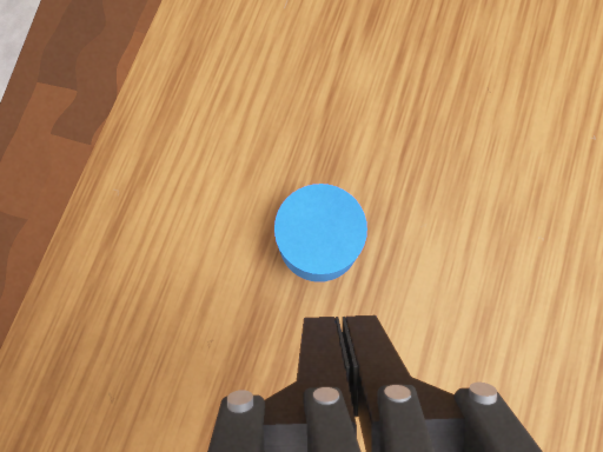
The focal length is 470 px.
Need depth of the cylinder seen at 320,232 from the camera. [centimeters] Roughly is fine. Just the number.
21
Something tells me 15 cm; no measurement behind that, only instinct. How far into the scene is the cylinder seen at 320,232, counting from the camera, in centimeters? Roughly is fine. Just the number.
21
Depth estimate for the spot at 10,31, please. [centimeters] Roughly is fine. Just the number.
131
